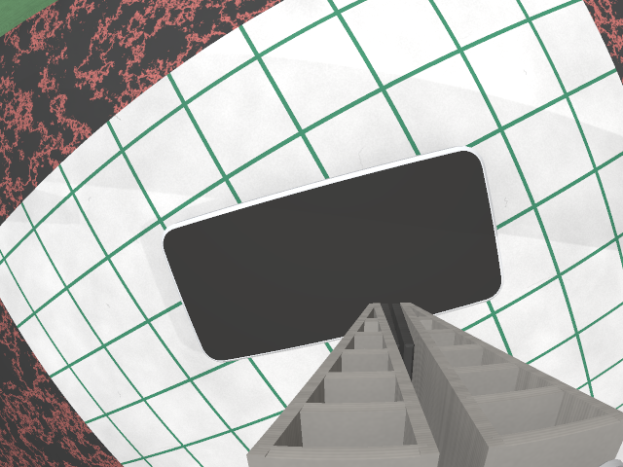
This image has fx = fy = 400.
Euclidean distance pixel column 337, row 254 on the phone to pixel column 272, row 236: 0.03 m.
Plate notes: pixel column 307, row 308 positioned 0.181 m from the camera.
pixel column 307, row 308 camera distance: 0.181 m.
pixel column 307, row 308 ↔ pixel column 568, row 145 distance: 0.149 m.
